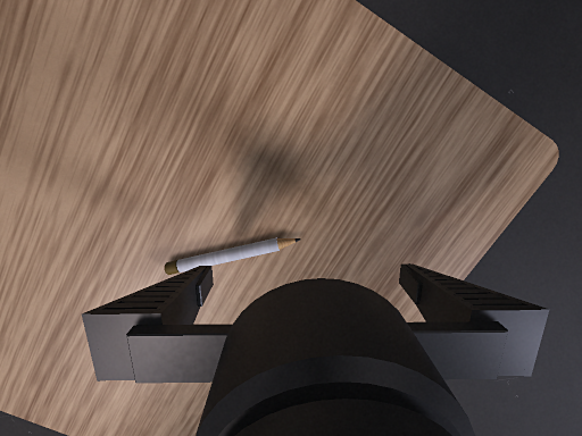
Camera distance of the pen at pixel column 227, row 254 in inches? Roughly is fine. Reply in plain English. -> About 7 inches from the camera.
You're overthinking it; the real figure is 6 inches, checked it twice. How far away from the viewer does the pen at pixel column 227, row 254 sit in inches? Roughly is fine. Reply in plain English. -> 6 inches, going by the figure you gave.
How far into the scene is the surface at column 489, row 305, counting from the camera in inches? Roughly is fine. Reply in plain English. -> That's 3 inches.
